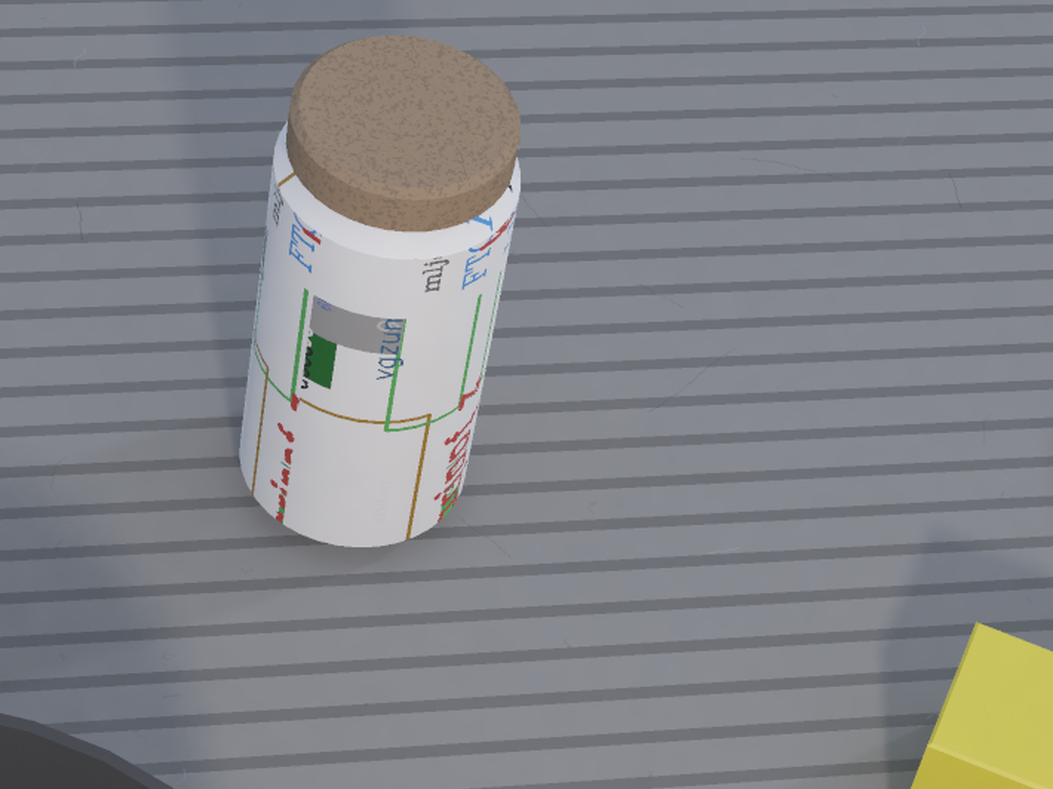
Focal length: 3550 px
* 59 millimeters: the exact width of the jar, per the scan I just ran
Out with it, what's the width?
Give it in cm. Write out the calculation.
Real size = 5.9 cm (from the question)
No estimate is needed, so the answer is 5.9 cm.
